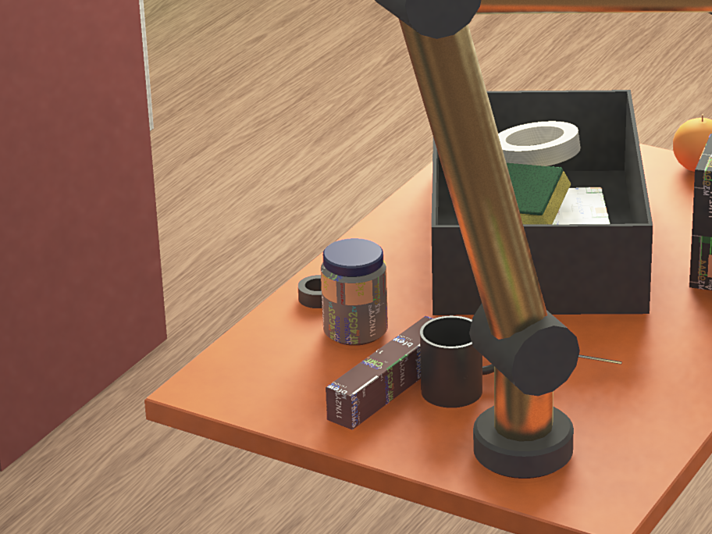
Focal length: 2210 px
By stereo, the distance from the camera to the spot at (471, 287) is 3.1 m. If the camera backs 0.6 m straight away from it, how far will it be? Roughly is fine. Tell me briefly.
That would be 3.7 m.
